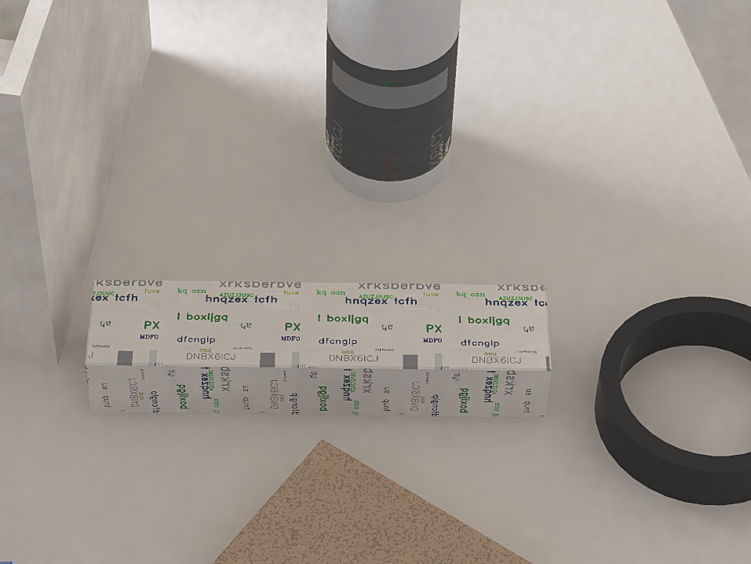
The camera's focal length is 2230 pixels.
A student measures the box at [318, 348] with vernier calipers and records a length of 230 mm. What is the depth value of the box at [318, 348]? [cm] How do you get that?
Physical span = 23.0 cm (your figure)
Endpoints: (87, 345), (549, 351)
Span in the image = sqrt((549 - 87)^2 + (351 - 345)^2) = 462 px
Depth = focal length * physical span / span in the image = 2230 * 23.0 / 462 = 111.0 cm
